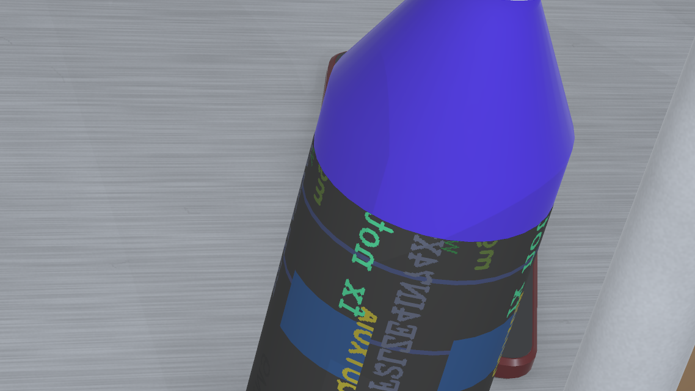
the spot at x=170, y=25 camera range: 0.823 m
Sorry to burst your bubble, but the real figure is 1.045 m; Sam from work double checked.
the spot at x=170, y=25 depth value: 1.045 m
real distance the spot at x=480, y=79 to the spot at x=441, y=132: 0.02 m
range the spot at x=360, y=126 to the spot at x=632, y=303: 0.222 m
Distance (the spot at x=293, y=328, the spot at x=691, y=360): 0.234 m
